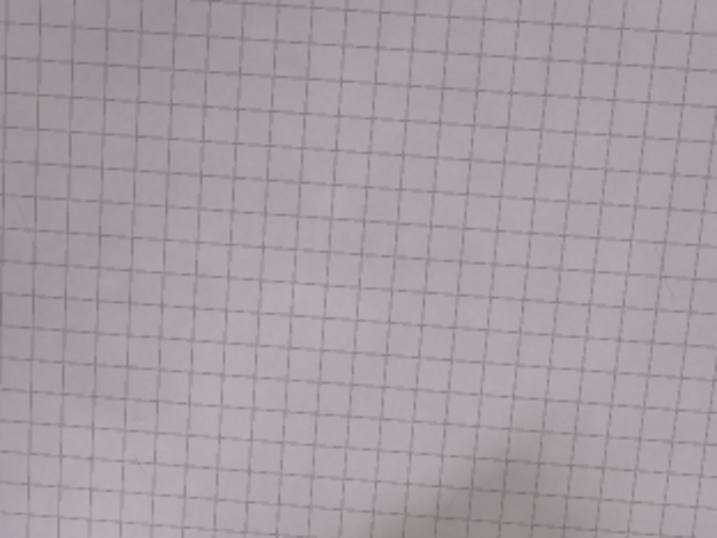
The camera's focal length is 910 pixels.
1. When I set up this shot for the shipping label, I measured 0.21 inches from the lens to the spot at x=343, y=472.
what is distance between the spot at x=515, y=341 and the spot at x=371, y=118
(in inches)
Approx. 2.9 inches.
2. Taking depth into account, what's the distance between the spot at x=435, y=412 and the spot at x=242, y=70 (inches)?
Approx. 4.3 inches.
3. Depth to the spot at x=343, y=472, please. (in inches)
Roughly 10.2 inches. The 0.21 inches figure must have the wrong number or unit.
